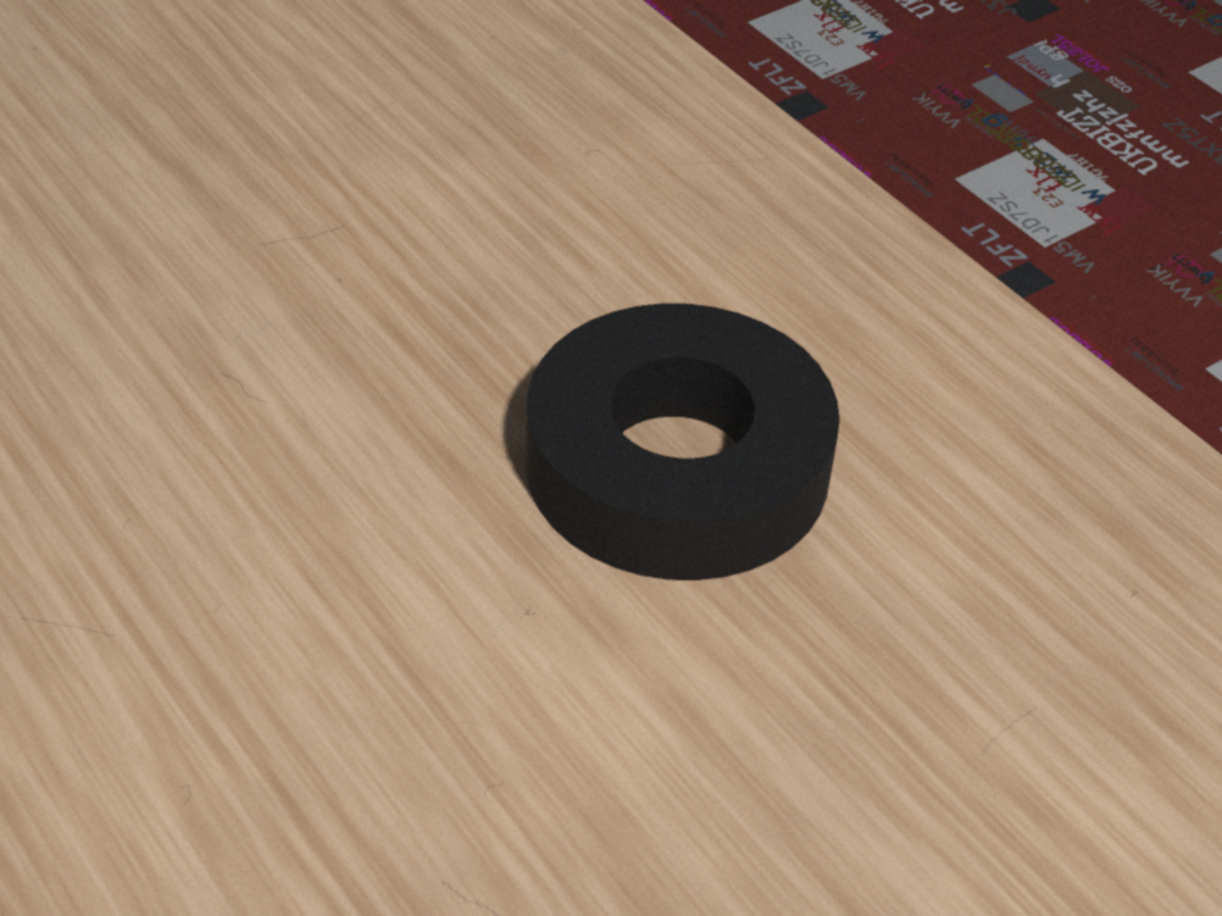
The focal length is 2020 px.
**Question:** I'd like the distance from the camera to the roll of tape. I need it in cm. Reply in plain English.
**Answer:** The depth is 42.9 cm.

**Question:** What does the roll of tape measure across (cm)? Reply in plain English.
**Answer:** I'd estimate 6.7 cm.

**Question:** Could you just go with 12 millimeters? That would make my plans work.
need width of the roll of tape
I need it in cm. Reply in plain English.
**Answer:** I'd put it at 6.7 cm.

